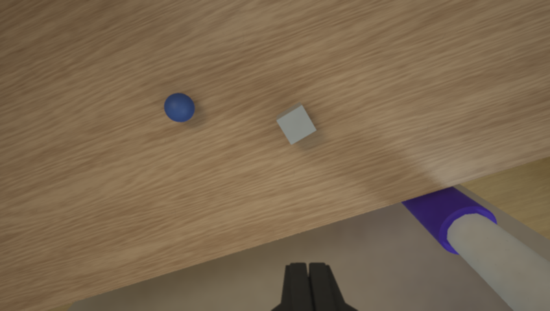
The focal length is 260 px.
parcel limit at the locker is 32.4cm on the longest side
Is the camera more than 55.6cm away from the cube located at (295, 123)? Nope.
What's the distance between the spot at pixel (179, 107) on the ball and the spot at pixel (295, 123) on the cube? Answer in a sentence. I get 15.3cm.
